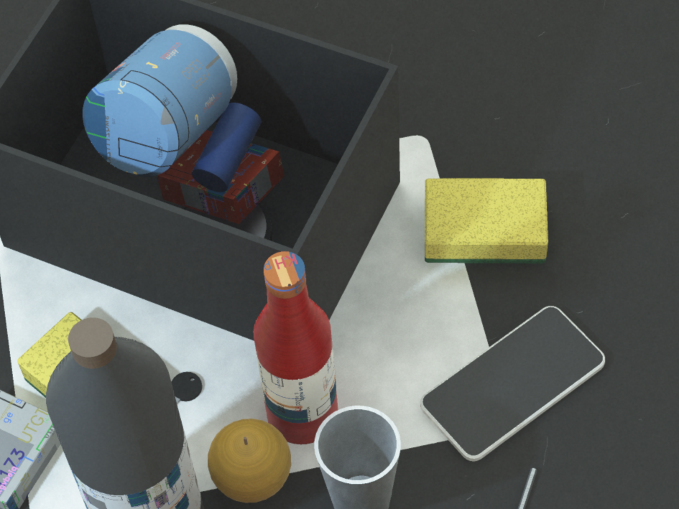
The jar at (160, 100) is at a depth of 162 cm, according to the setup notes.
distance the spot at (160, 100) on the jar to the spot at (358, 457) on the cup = 38 cm.
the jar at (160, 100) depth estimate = 162 cm.
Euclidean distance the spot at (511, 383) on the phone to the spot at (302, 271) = 32 cm.
